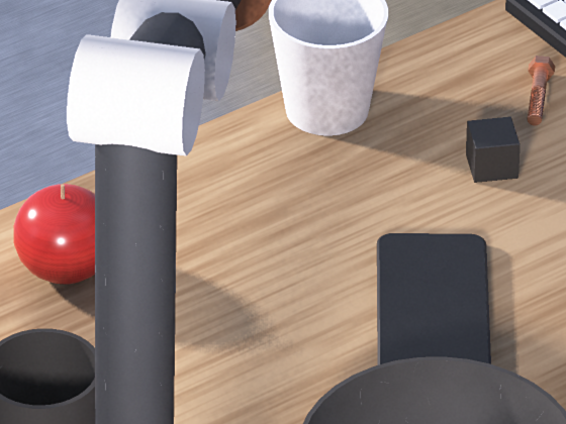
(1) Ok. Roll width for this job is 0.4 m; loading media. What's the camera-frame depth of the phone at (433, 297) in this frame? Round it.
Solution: Estimated at 2.6 m.
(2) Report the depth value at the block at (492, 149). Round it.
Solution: I'd estimate 2.7 m.
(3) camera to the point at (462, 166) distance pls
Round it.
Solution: Somewhere near 2.7 m.
